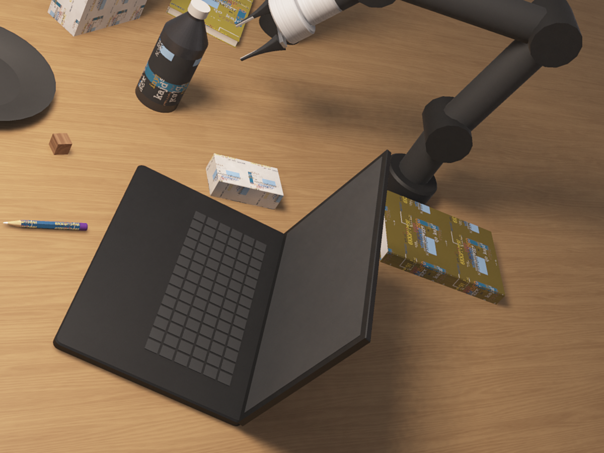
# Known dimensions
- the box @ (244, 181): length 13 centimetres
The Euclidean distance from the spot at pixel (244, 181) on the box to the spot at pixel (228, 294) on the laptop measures 24 centimetres.
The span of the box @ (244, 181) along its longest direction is 13 centimetres.
